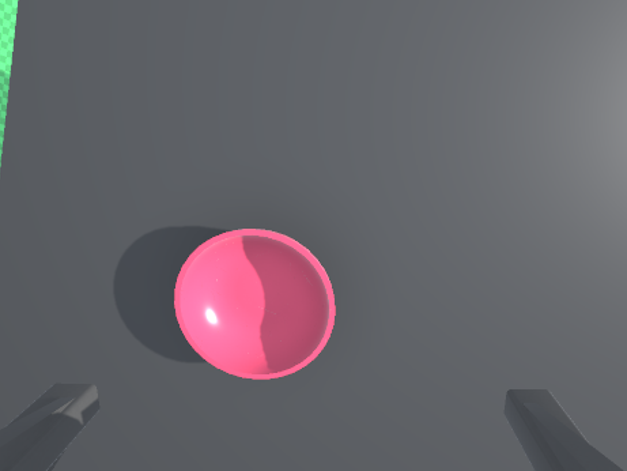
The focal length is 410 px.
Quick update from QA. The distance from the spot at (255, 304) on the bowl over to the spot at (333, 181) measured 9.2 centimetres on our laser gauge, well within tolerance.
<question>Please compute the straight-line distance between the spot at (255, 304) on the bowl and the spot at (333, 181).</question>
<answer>9.2 centimetres</answer>
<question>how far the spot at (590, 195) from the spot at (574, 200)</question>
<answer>Approximately 0.9 centimetres</answer>
